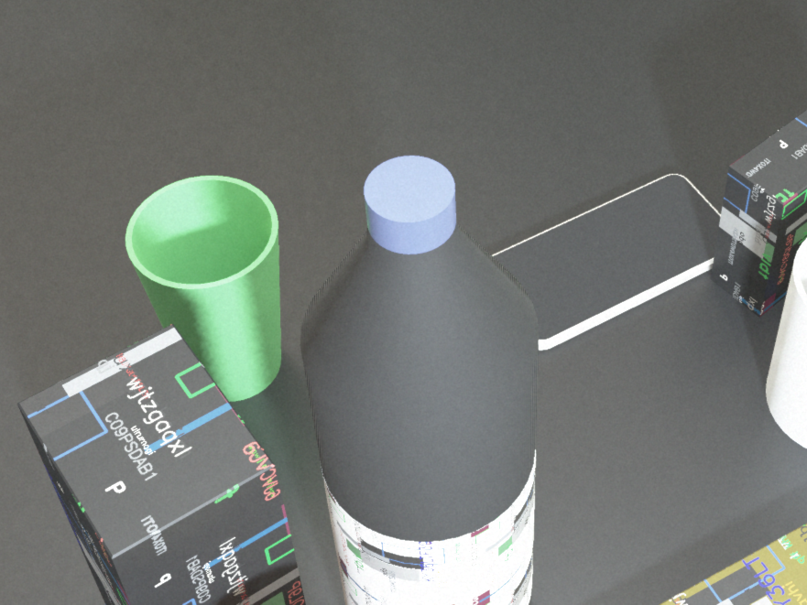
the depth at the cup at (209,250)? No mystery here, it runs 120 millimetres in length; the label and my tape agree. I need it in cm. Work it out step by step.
Real size = 12.0 cm, as given
Edge pixels: (177, 181), (272, 380)
Apparent size = sqrt((272 - 177)**2 + (380 - 181)**2) = 221 px
Focal length ~ 1480 px
Distance from the camera = focal length * real size / apparent size = 1480 * 12.0 / 221 = 80.4 cm
